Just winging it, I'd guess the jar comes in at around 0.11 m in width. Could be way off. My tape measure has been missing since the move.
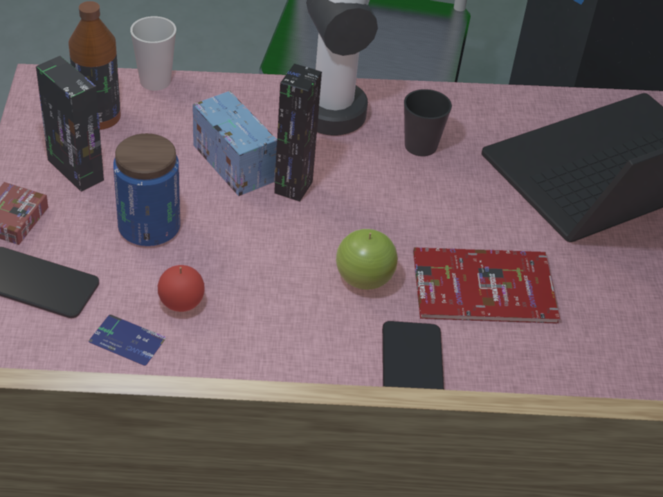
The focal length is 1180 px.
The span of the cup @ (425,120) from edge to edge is 0.06 m.
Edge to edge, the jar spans 0.08 m.
